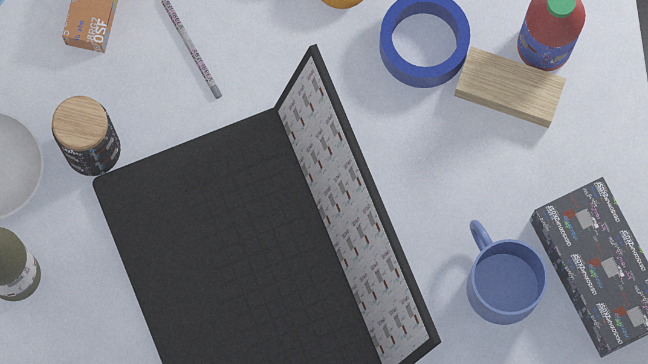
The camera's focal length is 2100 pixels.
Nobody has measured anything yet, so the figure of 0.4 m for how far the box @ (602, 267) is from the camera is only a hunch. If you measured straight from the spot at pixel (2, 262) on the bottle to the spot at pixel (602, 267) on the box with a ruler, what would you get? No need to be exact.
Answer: Straight line: 0.6 m.
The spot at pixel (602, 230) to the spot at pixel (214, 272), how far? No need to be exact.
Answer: approx 0.4 m
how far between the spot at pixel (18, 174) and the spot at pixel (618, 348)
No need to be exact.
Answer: It comes to 0.7 m.
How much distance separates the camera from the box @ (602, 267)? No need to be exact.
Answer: 2.3 m, roughly.
